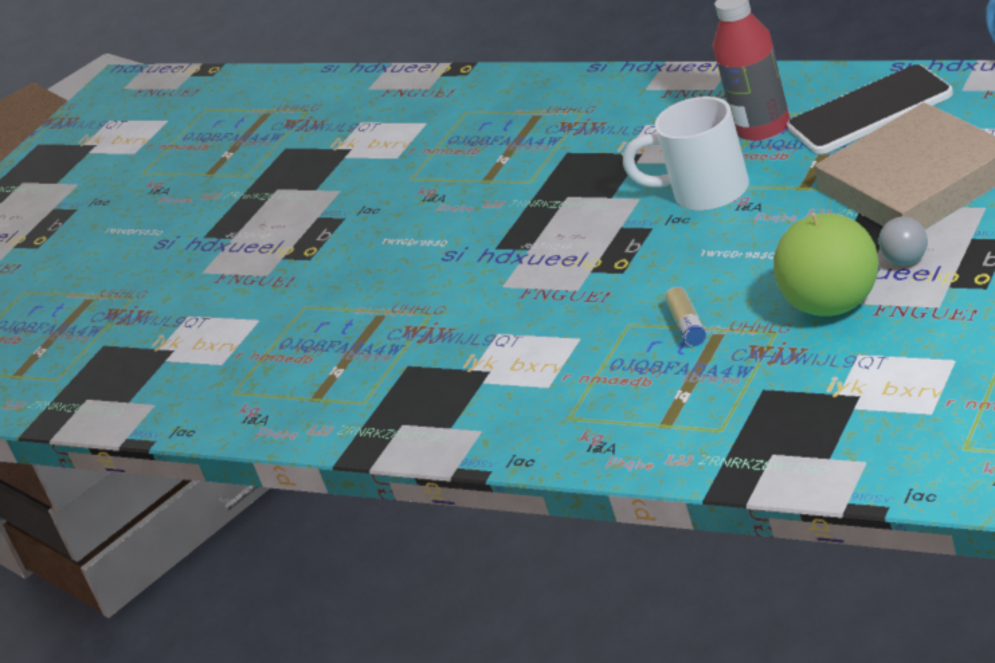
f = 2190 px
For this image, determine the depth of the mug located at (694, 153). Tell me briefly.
1.91 m, roughly.
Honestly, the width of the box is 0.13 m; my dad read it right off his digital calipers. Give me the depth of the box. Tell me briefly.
The depth is 1.82 m.
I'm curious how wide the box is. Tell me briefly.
The answer is 0.13 m.
